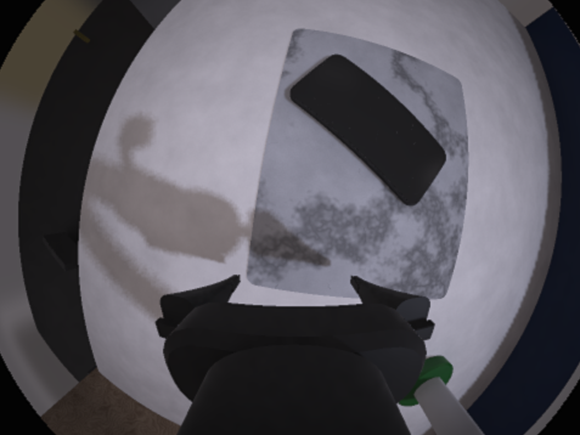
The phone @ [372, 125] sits 154 mm from the camera.
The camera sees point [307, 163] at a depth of 166 mm.
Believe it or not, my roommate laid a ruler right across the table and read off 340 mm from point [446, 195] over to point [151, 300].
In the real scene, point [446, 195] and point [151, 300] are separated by 340 mm, point to point.
